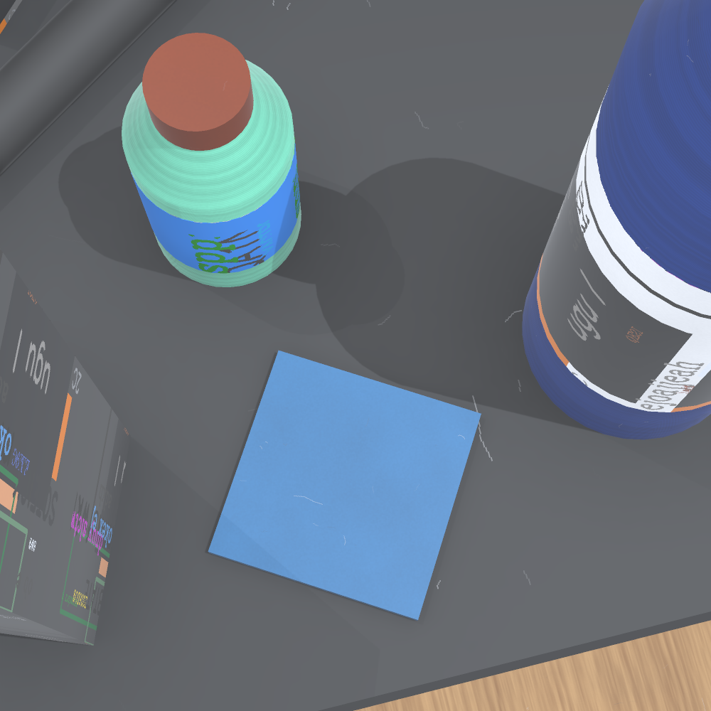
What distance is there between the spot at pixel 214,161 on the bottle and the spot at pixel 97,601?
Around 147 mm.
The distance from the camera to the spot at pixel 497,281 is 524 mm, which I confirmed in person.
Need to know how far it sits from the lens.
524 mm.
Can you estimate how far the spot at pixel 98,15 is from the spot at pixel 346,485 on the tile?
Around 195 mm.
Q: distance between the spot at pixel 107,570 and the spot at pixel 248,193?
Around 145 mm.
